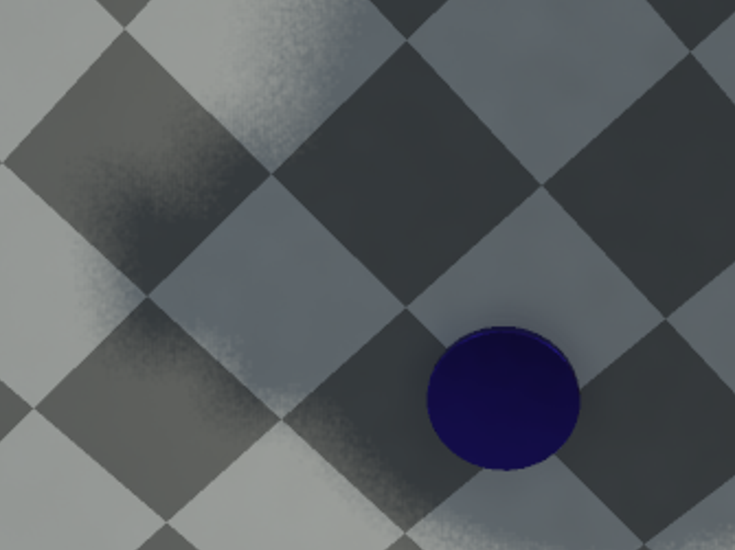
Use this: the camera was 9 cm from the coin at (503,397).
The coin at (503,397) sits 9 cm from the camera.
